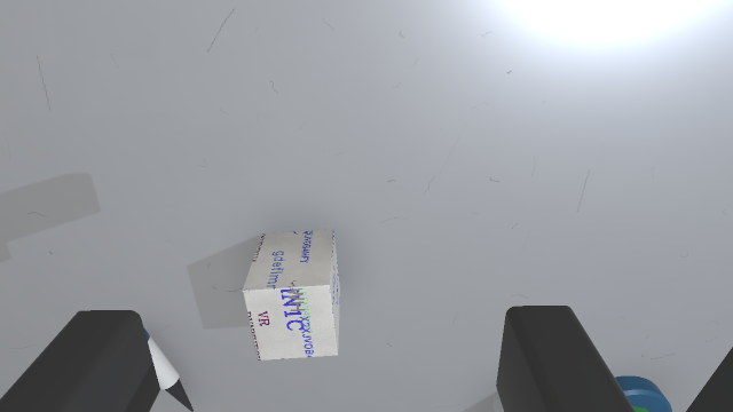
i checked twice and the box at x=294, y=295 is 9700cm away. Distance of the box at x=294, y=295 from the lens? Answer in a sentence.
About 31.1cm, going by the photo. Is 9700cm a typo?
